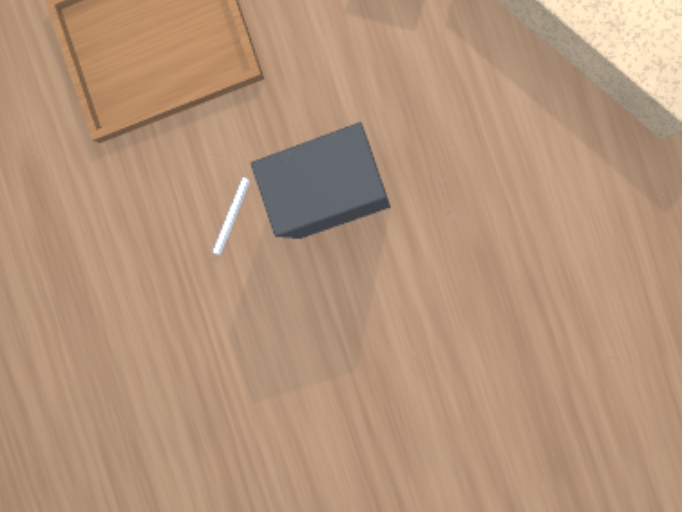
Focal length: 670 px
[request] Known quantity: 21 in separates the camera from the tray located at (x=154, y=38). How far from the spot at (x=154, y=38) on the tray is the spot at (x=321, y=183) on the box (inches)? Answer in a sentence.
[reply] The direct distance between the spot at (x=321, y=183) on the box and the spot at (x=154, y=38) on the tray works out to 8.5 in.
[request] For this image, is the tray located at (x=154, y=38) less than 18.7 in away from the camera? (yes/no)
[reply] no
